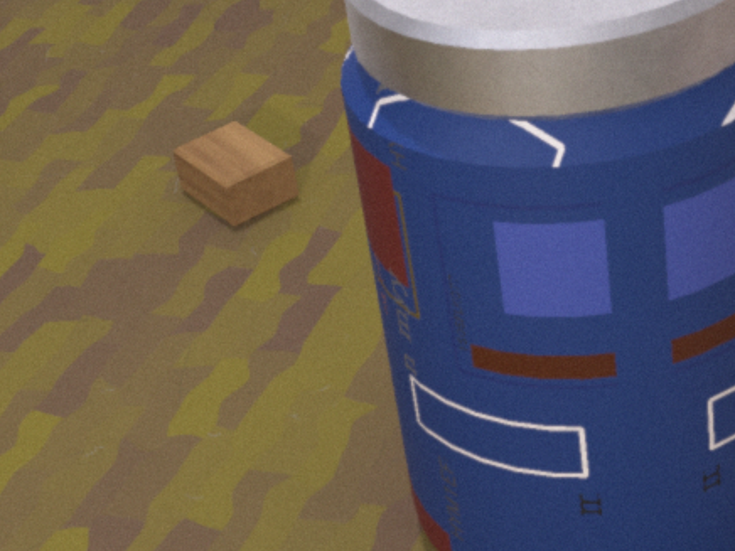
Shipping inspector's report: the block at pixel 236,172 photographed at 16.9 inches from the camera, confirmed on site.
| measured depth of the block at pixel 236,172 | 16.9 inches |
